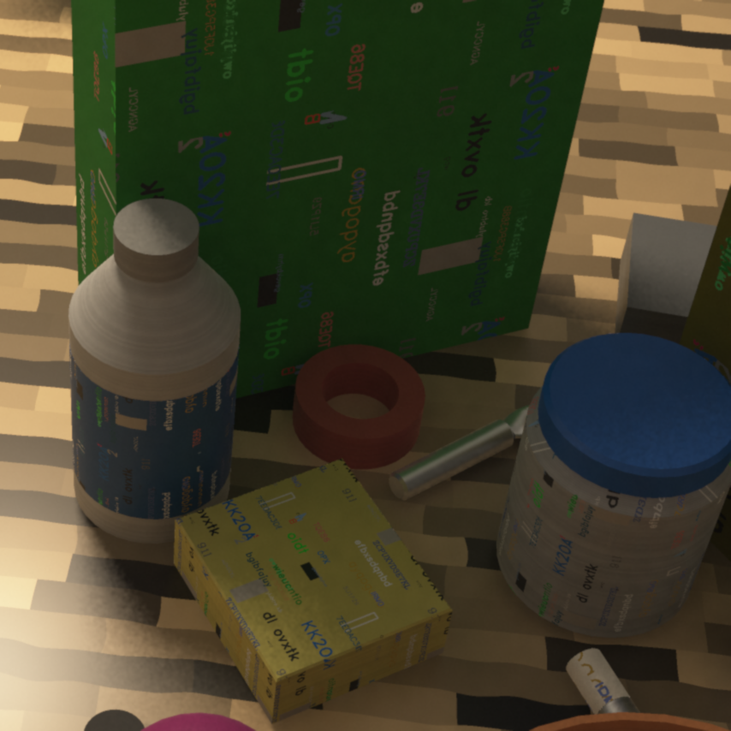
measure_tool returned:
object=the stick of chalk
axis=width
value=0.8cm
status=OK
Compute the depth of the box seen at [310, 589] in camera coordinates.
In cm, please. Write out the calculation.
Actual size ≈ 7.7 cm
Edges: (220, 640), (396, 533)
Size in pixels = sqrt((396 - 220)^2 + (640 - 533)^2) = 206 px
Focal length ≈ 1760 px
Depth = focal length * actual size / size in pixels = 1760 * 7.7 / 206 = 65.8 cm
